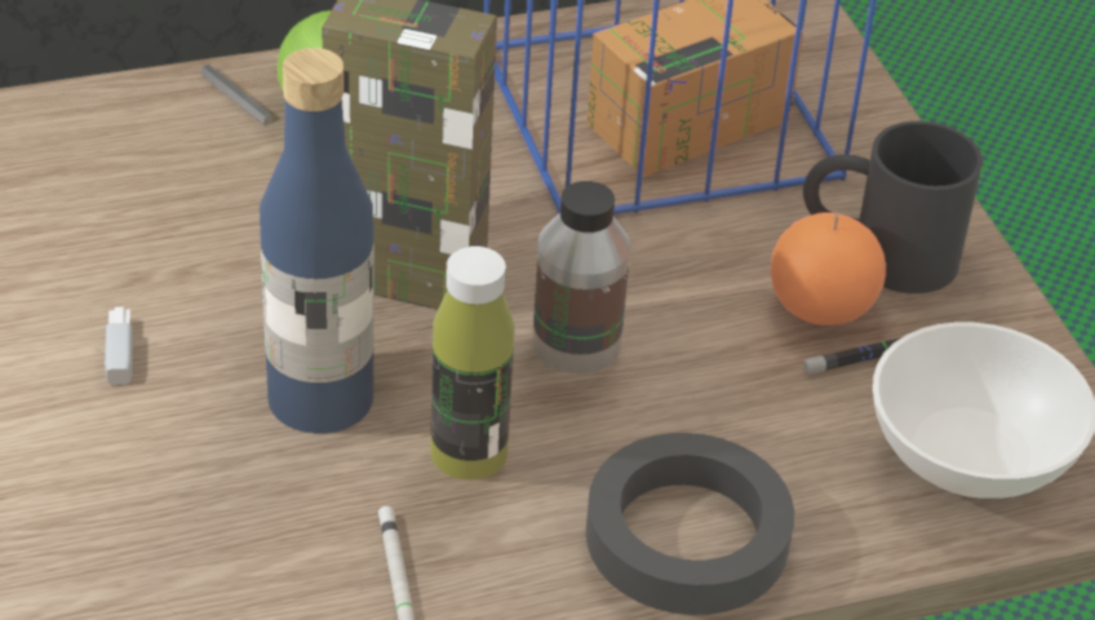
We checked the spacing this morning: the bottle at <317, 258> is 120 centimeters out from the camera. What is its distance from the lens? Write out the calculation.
Depth ≈ 120.0 cm (from the question)
So the depth is 120.0 cm.
